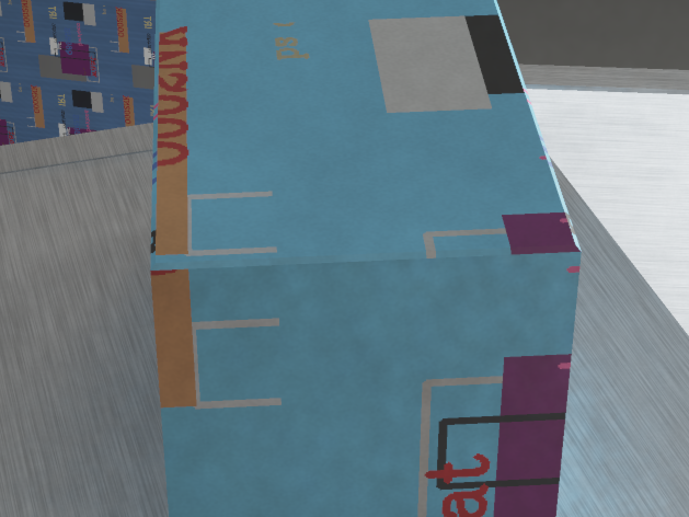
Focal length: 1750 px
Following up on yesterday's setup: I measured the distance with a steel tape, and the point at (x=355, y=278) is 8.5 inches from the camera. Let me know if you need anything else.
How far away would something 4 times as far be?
That comes to 34 inches.

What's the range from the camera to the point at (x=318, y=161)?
That's 9.2 inches.

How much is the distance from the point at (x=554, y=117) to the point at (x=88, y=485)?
6.6 inches

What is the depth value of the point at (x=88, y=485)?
11.7 inches.

